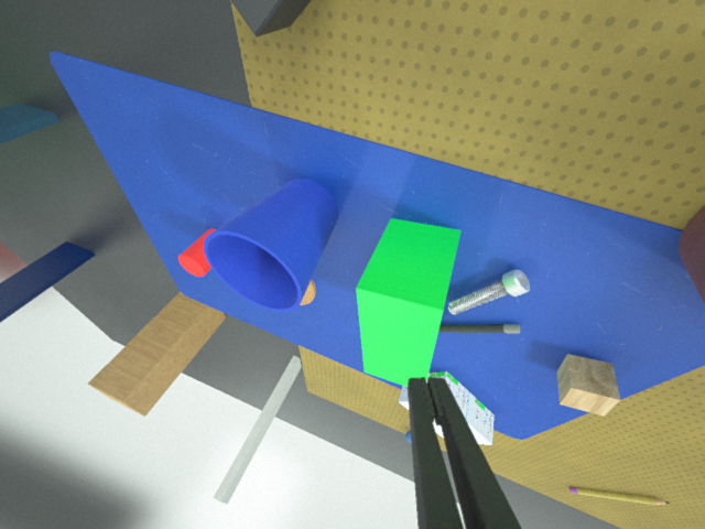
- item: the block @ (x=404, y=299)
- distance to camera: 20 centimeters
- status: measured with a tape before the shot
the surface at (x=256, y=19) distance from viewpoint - 16 centimeters
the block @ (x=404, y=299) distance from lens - 20 centimeters
